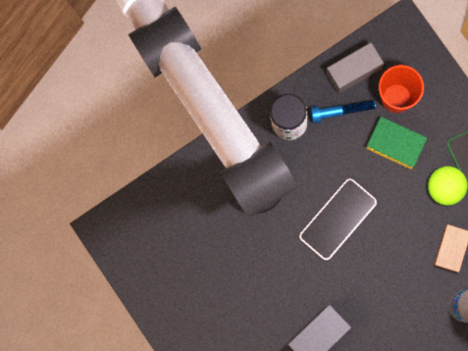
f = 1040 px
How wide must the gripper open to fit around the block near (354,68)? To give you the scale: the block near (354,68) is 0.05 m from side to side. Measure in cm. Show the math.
Physical size = 5.0 cm (as stated)
No estimate is needed, so the answer is 5.0 cm.
